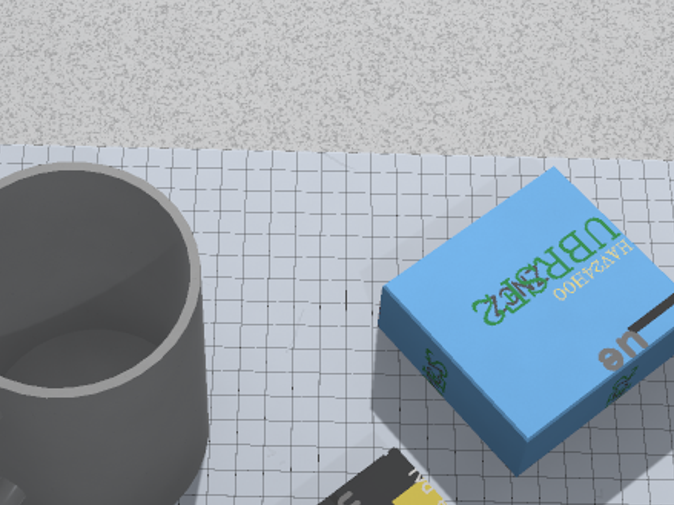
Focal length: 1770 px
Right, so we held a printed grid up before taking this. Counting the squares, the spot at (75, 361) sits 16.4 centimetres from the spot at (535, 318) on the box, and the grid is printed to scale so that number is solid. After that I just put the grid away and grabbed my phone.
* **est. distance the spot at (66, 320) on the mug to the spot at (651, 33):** 133.3 centimetres
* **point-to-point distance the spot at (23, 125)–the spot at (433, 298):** 121.7 centimetres
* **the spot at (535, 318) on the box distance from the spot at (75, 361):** 16.4 centimetres
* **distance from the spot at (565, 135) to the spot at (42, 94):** 53.4 centimetres
